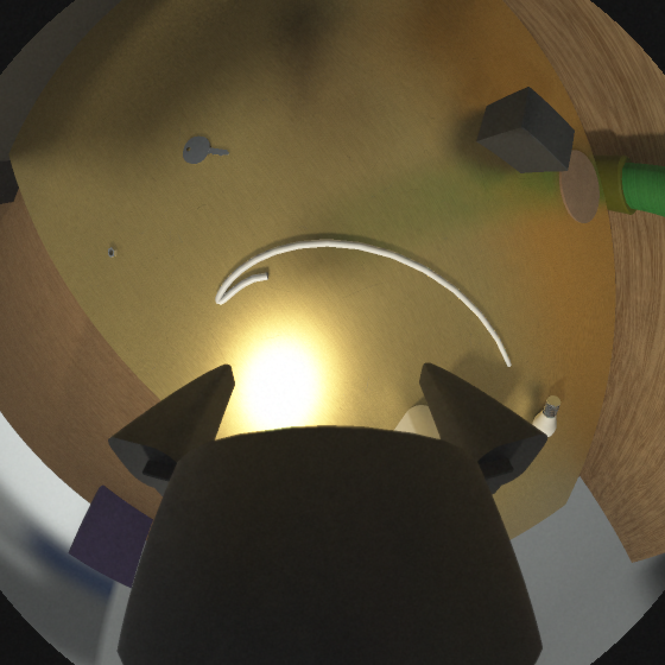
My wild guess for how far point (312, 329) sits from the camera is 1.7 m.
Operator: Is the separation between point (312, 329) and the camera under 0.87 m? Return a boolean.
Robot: True
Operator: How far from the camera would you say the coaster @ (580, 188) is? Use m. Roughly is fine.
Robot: 0.17 m.
